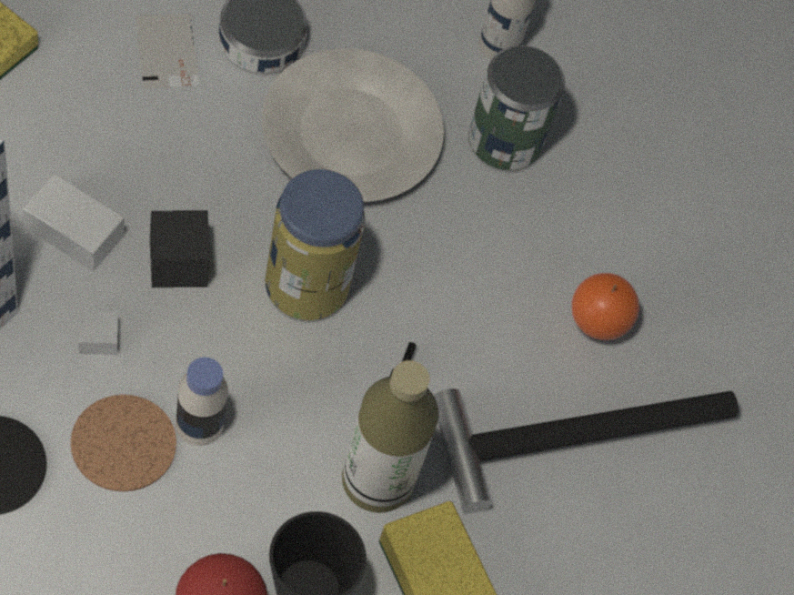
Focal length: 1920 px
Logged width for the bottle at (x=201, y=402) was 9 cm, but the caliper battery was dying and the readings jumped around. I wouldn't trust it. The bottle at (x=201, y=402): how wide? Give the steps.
Distance ≈ 162.3 cm
Edges: (177, 398), (226, 403)
Size in pixels = sqrt((226 - 177)^2 + (403 - 398)^2) = 49 px
Actual size = distance * size in pixels / focal length = 162.3 * 49 / 1920 = 4.1 cm
